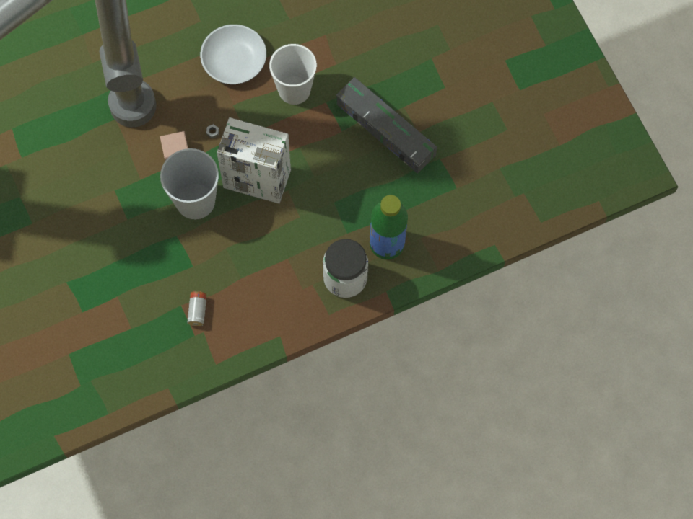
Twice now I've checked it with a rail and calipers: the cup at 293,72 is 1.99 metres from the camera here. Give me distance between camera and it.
1.99 metres
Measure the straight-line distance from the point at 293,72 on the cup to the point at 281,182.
0.17 metres
